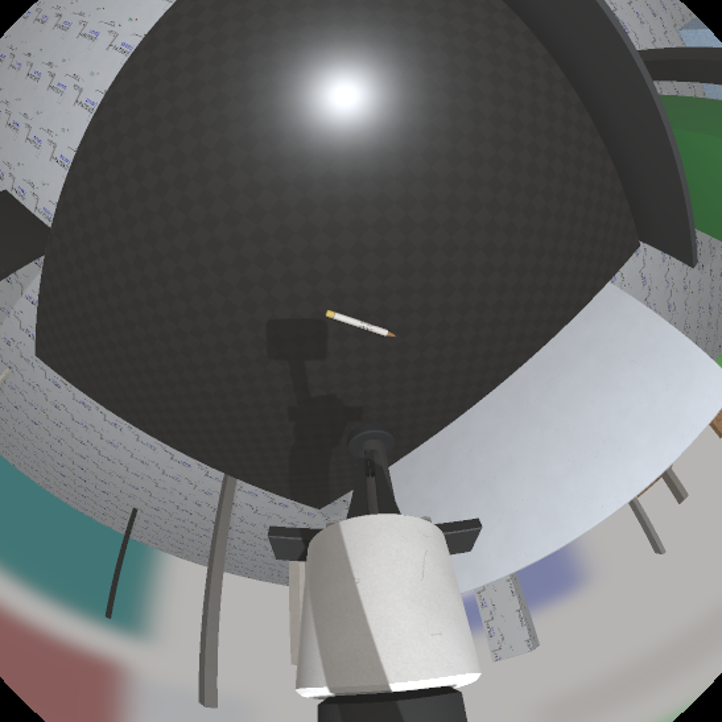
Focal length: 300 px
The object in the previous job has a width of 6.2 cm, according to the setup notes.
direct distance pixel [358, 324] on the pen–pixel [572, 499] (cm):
55.7
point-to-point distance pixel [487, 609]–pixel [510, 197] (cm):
220.8
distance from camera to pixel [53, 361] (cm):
37.2
